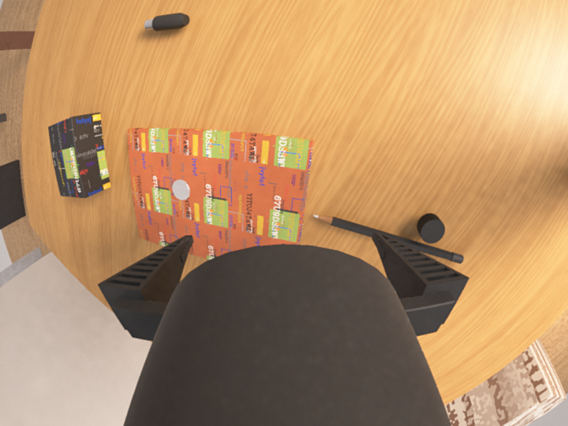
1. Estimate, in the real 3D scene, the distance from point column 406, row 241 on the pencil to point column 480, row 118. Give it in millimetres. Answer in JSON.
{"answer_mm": 122}
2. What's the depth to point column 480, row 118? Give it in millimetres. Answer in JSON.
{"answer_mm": 144}
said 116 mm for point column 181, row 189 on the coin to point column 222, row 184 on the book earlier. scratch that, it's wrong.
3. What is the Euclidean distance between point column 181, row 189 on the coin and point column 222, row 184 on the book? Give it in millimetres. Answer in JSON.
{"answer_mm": 45}
